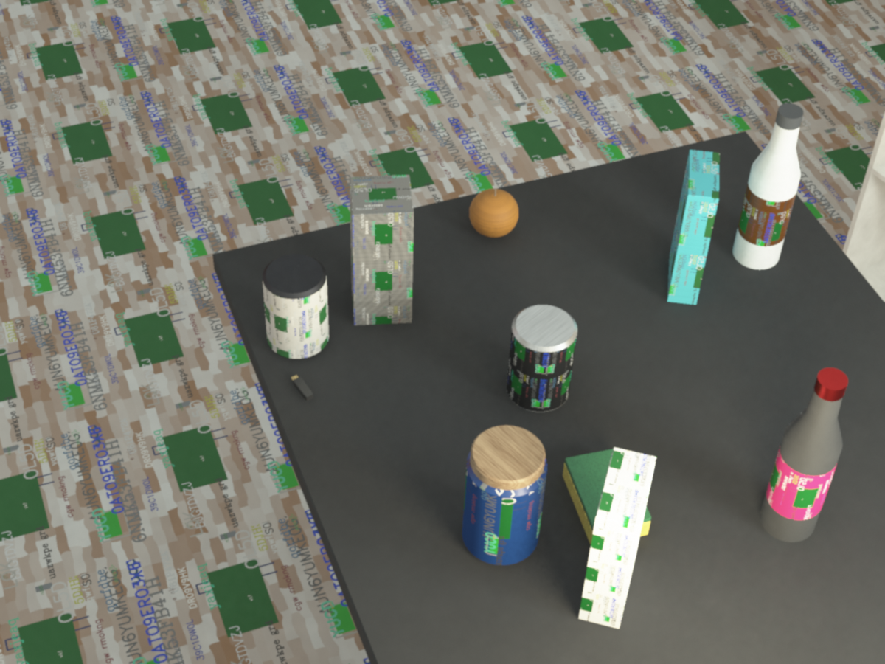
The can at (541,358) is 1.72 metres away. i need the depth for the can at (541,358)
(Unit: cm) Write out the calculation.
Depth: about 172.0 cm (from the question)
There's nothing to calculate: the depth is 172.0 cm.
